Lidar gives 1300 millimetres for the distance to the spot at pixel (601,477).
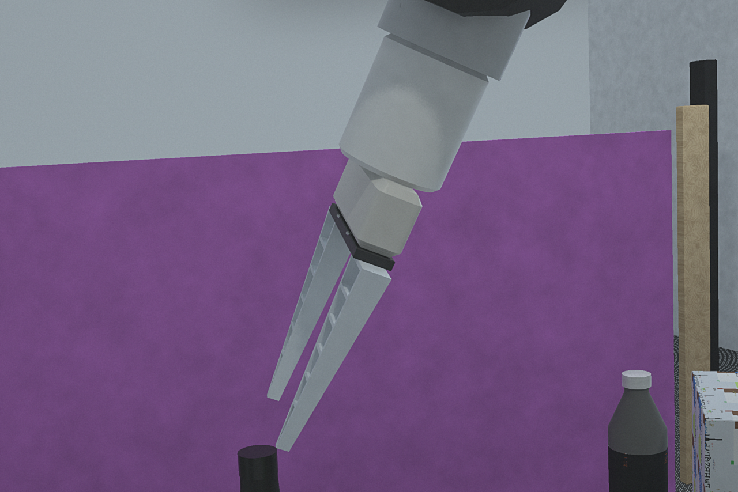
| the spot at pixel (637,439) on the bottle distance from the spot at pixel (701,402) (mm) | 160 |
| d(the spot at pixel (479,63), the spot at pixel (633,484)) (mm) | 623 |
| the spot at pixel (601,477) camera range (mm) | 1300 |
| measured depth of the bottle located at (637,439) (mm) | 944 |
